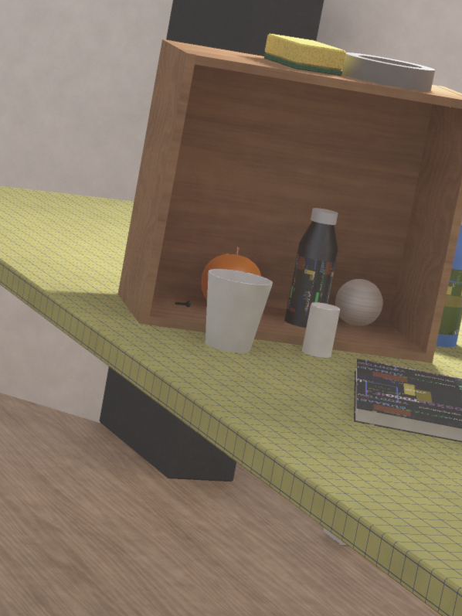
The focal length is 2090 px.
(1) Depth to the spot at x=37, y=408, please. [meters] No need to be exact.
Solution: 5.5 metres
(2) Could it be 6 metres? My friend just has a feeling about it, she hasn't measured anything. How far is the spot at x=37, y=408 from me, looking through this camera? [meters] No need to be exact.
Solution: 5.5 metres
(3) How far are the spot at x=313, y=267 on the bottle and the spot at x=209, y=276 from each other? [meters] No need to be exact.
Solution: 0.2 metres
